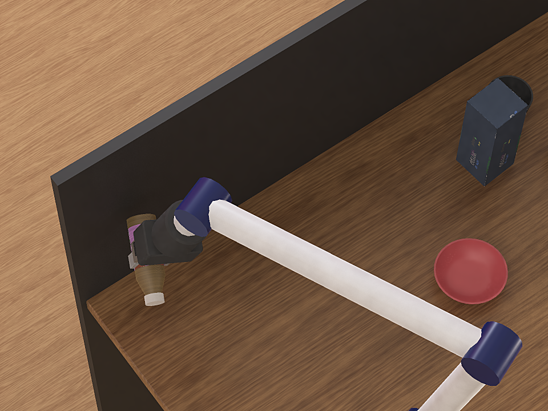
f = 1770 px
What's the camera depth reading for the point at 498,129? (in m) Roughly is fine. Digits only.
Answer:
2.9
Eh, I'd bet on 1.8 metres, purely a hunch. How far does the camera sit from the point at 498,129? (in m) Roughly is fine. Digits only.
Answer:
2.9
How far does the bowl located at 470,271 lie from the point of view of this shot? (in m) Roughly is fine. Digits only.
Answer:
3
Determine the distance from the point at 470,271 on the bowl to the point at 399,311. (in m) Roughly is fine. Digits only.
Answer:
0.6
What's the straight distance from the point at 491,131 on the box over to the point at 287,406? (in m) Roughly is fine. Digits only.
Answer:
0.6
